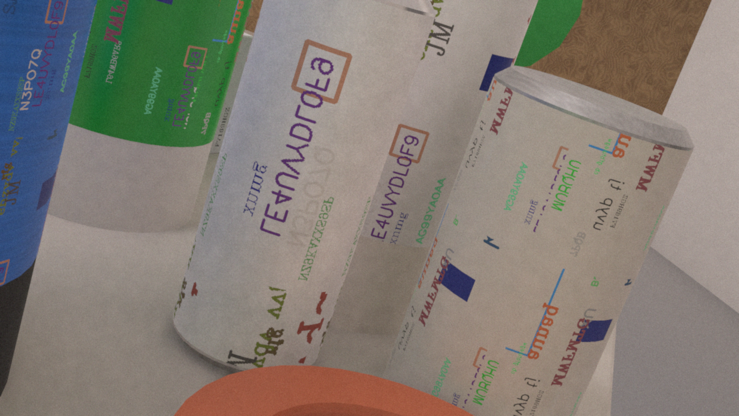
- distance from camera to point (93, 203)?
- Approximately 364mm
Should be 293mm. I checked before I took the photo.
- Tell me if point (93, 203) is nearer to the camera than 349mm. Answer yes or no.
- Yes
